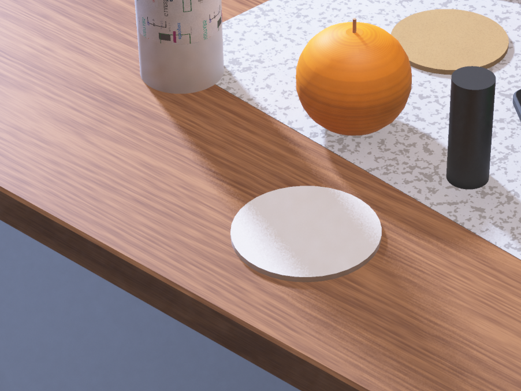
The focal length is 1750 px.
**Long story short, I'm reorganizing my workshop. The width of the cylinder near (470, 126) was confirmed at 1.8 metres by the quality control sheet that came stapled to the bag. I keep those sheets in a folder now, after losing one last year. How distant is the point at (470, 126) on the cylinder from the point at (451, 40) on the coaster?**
0.187 metres.

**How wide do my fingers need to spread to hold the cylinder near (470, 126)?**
I think there's been a mix-up: it looks like 0.028 metres, not 1.8 metres.

